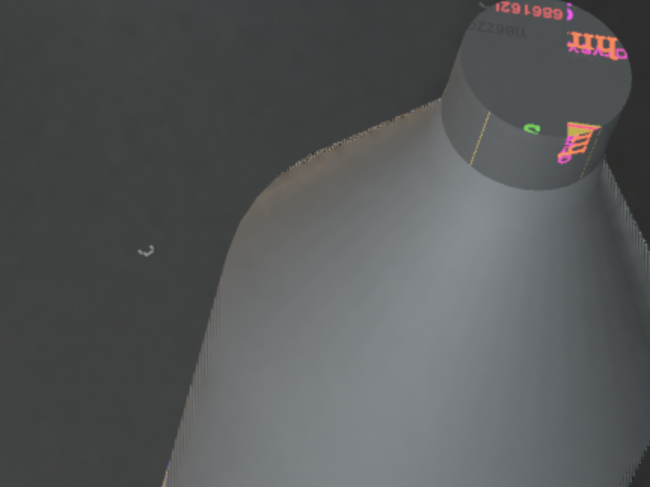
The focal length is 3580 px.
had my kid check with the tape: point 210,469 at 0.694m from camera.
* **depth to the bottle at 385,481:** 0.653m
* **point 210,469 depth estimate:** 0.694m
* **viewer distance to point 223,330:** 0.671m
